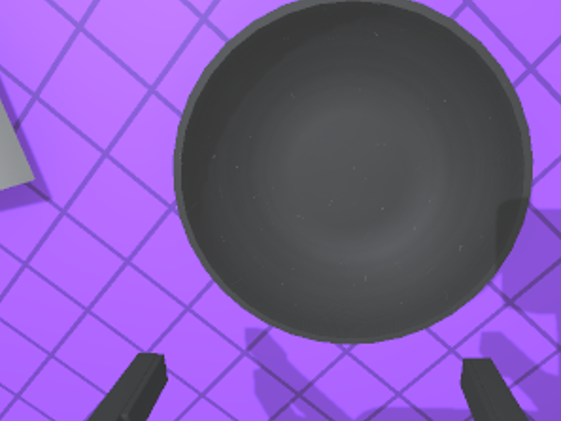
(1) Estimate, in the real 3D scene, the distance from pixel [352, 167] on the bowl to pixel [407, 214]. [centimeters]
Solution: 3.3
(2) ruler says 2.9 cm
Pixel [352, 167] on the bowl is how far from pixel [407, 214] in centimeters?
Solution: 2.9
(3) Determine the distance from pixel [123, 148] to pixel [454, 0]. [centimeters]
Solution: 13.7
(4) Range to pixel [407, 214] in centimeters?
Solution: 16.9
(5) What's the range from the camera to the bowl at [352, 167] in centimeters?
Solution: 16.8
